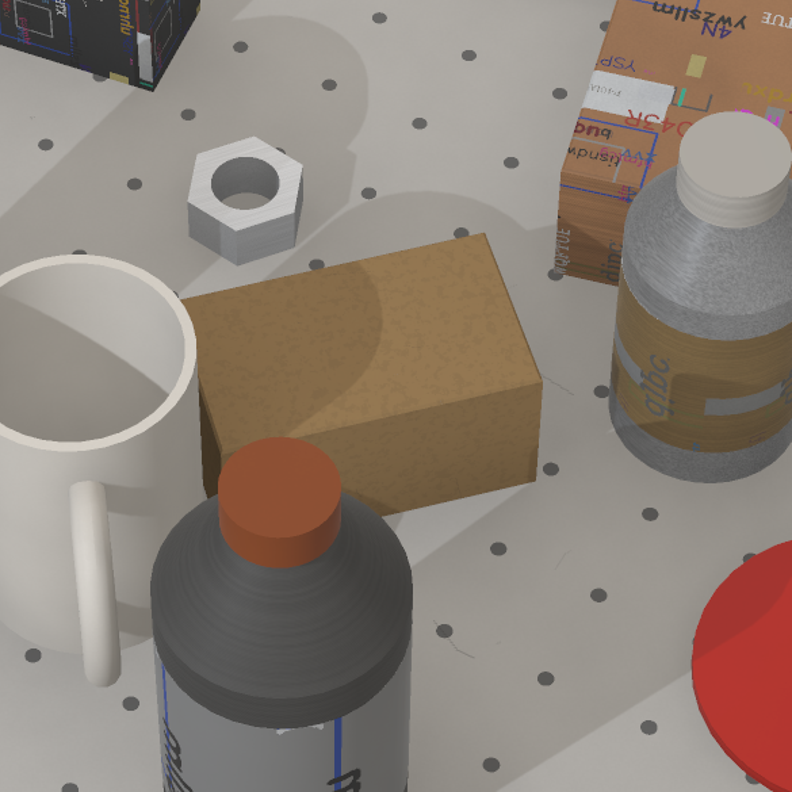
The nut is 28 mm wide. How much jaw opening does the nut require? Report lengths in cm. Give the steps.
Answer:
Real size ≈ 2.8 cm (your figure)
So the width is 2.8 cm.
